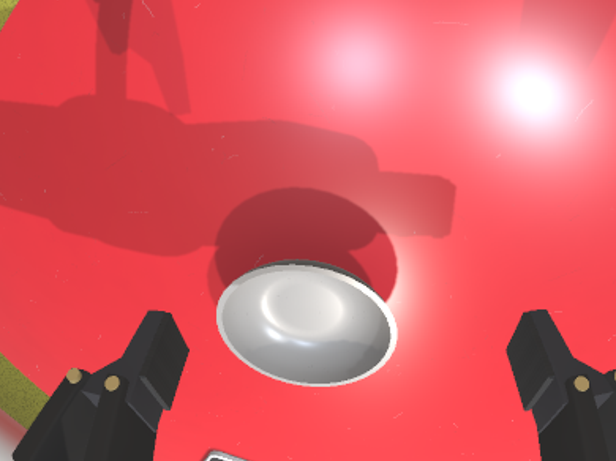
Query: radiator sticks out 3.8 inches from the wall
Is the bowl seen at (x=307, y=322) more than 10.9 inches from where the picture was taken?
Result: No
